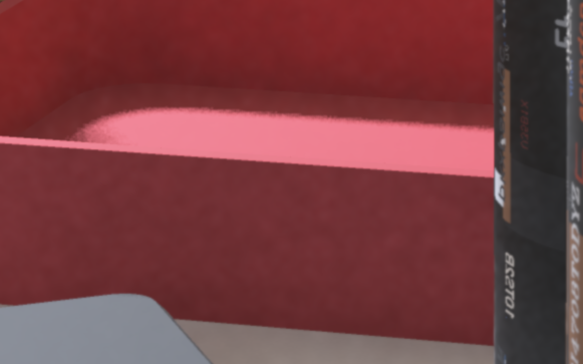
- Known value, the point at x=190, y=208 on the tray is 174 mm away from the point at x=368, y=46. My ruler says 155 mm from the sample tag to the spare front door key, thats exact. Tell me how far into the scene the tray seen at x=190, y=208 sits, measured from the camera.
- 694 mm
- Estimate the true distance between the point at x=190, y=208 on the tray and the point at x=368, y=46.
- 174 mm
